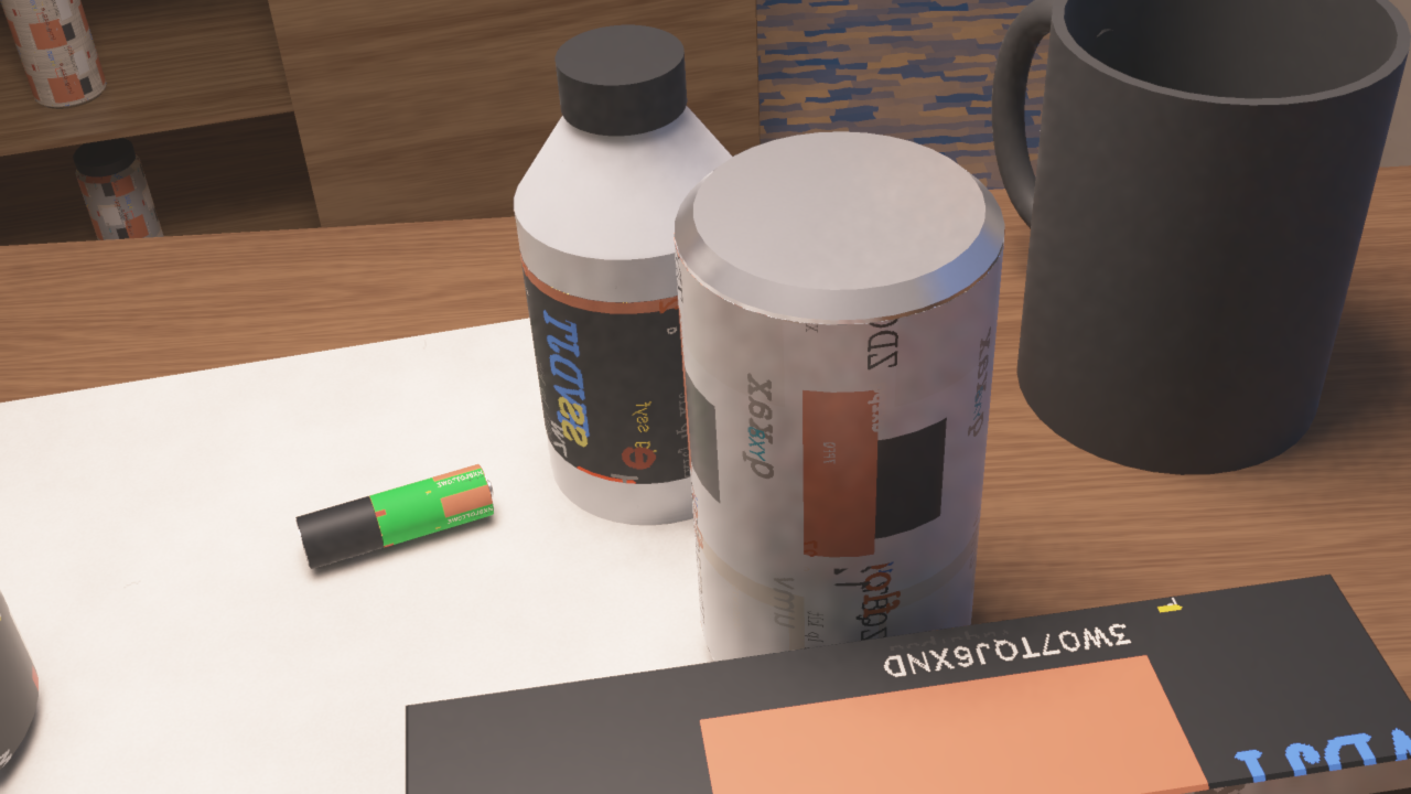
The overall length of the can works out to 109 millimetres.
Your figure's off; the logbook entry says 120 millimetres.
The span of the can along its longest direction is 120 millimetres.
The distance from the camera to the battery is 455 millimetres.
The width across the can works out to 69 millimetres.
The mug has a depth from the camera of 420 millimetres.
